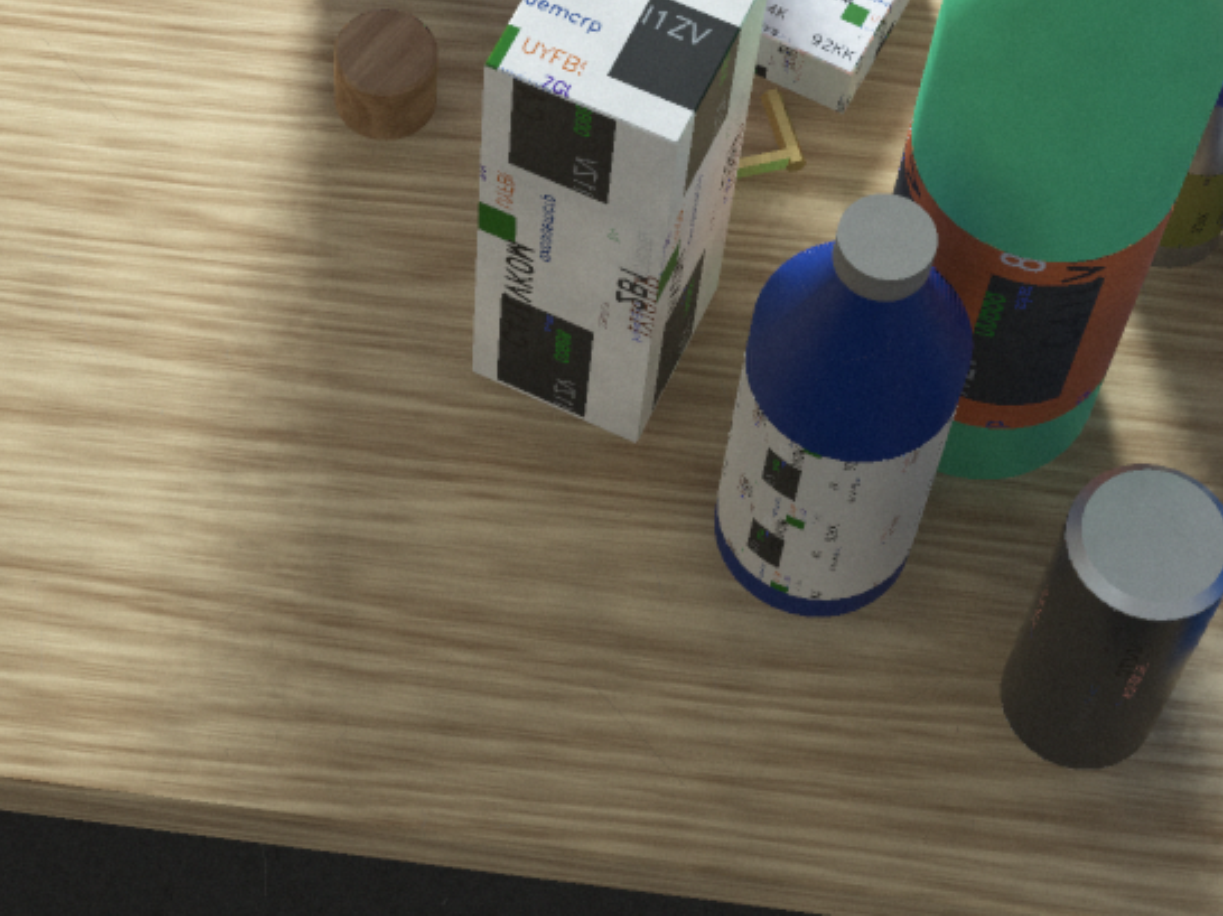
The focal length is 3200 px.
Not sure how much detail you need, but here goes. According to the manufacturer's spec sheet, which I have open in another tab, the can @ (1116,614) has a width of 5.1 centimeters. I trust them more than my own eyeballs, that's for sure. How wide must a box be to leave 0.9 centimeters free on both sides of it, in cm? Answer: 6.9 centimeters.
